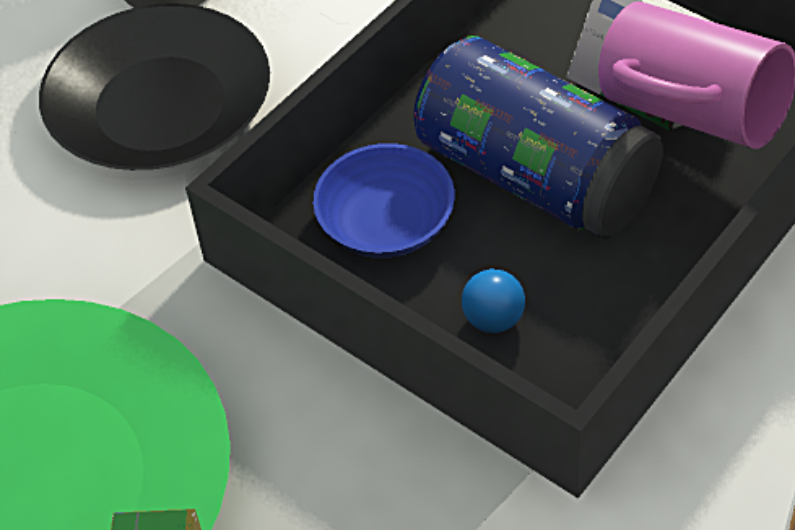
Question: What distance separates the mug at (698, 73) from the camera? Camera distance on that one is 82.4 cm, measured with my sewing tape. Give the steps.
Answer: Distance = 82.4 cm (given)
There's nothing to calculate: the depth is 82.4 cm.
